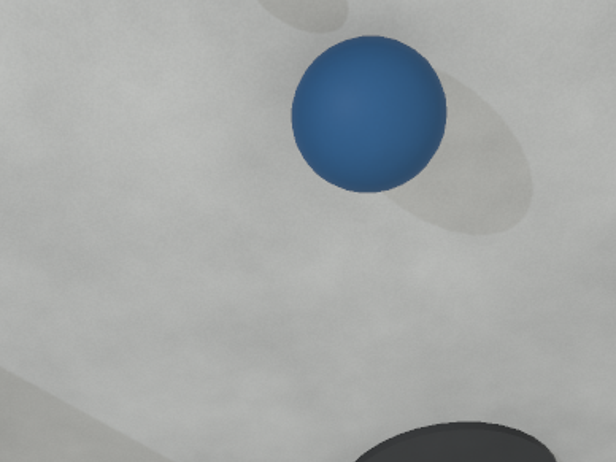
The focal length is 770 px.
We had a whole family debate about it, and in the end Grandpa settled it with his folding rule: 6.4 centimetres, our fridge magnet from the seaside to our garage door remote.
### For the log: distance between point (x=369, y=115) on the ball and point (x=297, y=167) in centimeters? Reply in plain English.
About 5.4 centimetres, straight-line.

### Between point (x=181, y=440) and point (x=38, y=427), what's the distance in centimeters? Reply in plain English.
Close to 5.6 centimetres.

